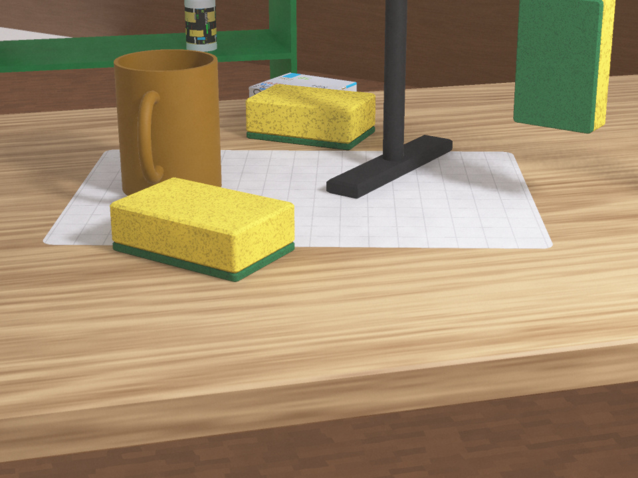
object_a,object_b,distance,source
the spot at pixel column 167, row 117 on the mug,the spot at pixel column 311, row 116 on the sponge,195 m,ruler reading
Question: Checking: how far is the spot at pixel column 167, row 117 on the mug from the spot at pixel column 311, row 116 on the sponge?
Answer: That 195 m doesn't fit this picture. I'd estimate 195 mm.

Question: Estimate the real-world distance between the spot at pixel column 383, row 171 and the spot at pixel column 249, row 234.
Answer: 216 mm

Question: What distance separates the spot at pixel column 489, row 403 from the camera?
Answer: 2205 mm

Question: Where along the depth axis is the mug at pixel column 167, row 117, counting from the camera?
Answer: 891 mm

